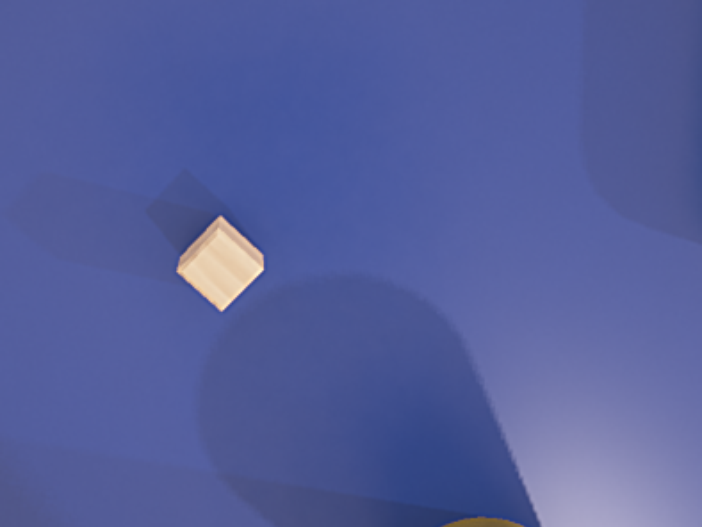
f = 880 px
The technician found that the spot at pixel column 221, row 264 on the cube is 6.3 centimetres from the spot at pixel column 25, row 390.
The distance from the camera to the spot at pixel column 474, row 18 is 19.9 centimetres.
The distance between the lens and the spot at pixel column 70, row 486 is 21.8 centimetres.
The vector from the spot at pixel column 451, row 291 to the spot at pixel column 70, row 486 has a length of 10.9 centimetres.
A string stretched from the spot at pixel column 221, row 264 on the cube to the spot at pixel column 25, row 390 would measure 6.3 centimetres.
